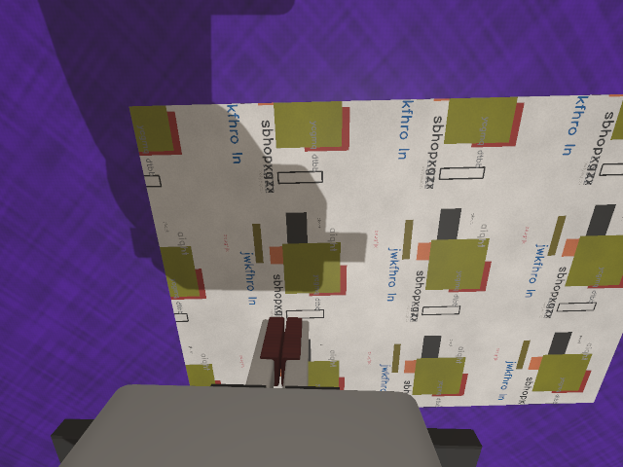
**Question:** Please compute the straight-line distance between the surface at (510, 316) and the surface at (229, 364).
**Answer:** 19.1 cm.

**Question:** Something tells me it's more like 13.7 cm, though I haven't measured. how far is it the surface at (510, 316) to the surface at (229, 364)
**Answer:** 19.1 cm.

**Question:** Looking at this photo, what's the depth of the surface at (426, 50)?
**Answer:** 13.8 cm.

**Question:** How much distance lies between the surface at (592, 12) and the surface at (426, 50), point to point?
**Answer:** 7.6 cm.

